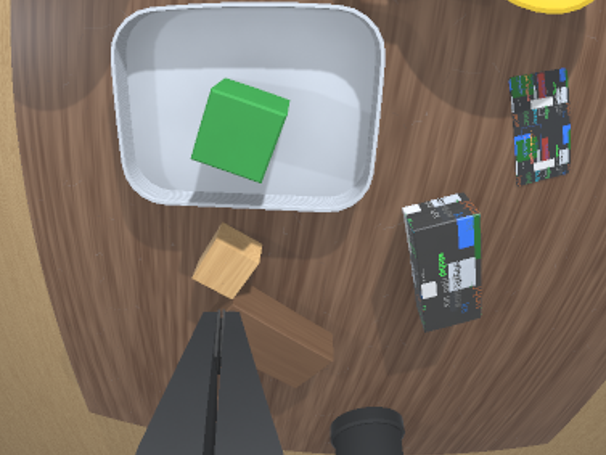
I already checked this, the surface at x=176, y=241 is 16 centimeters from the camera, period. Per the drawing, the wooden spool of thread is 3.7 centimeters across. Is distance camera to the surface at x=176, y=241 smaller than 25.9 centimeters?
yes

